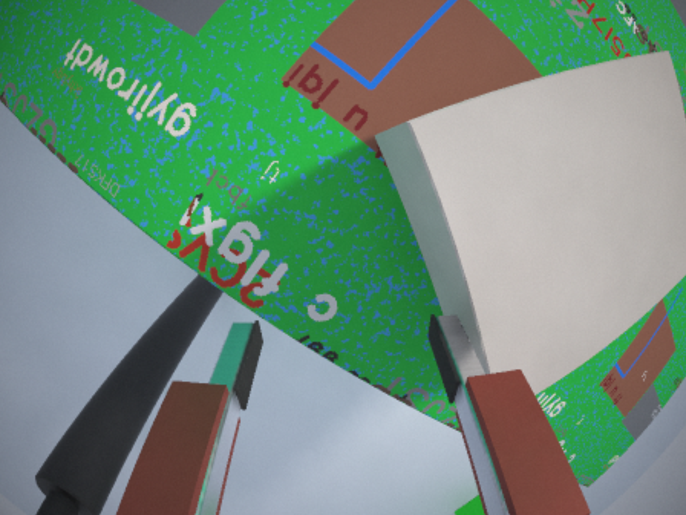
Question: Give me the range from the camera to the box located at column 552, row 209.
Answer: It's about 10.5cm away.

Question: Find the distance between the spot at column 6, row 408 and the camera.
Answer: Estimated at 101.5cm.

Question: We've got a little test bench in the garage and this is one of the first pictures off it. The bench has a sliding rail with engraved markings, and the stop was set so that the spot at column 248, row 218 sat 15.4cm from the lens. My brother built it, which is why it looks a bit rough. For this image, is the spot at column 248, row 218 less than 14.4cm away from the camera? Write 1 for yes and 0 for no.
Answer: 0

